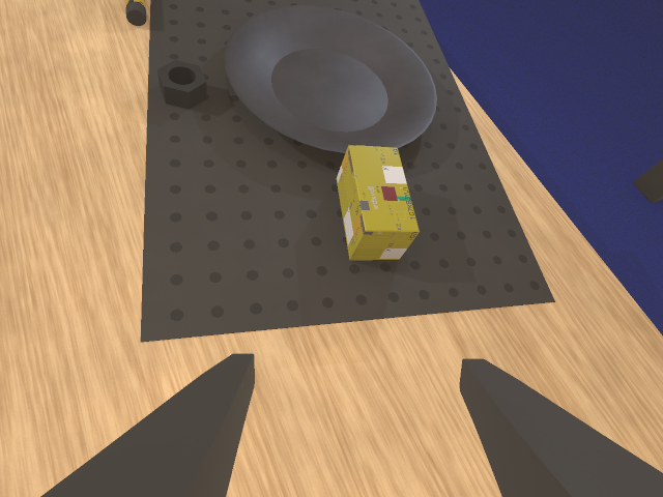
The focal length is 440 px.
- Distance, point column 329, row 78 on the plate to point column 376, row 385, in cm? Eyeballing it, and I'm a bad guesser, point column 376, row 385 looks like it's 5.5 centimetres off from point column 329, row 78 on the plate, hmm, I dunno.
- 32.6 centimetres
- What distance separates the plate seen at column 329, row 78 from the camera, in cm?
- 47.2 centimetres
